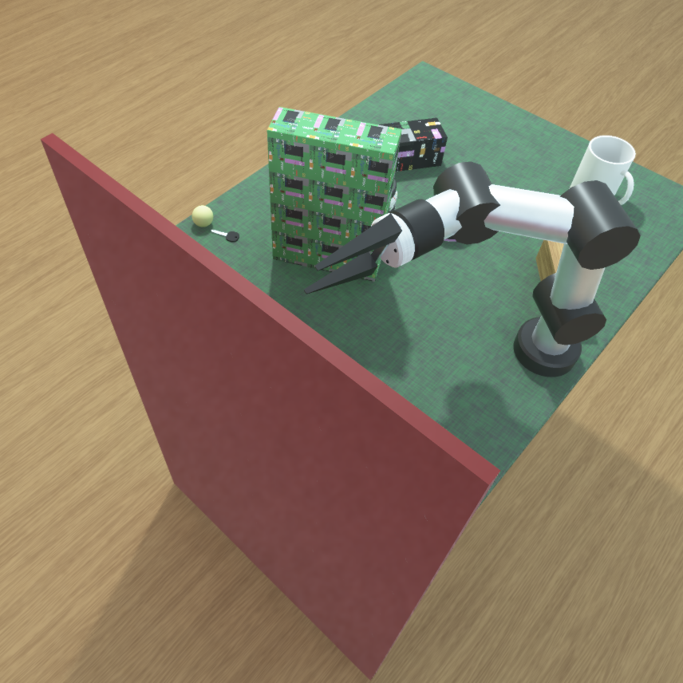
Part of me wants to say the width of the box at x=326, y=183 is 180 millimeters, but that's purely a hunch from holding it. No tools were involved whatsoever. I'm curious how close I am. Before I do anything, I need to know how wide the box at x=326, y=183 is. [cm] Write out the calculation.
Distance from the camera ~ 100.1 cm
Edges: (269, 183), (390, 202)
Size in the image = sqrt((390 - 269)**2 + (202 - 183)**2) = 122 px
Focal length ~ 640 px
Real size = distance from the camera * size in the image / focal length = 100.1 * 122 / 640 = 19.1 cm
